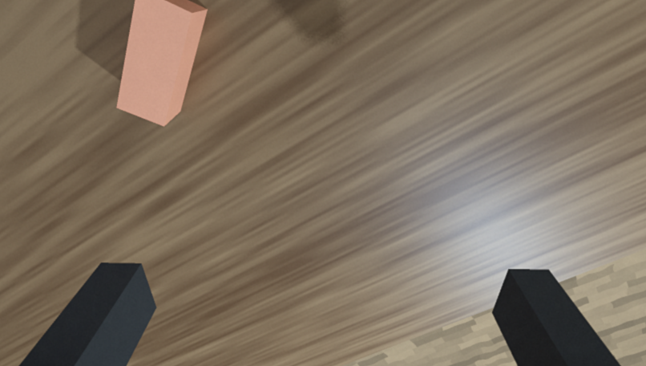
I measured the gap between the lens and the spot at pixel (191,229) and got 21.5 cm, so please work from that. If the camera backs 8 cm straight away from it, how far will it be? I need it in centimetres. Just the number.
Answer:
29.5
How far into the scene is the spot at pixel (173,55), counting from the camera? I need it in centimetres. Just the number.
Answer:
14.5
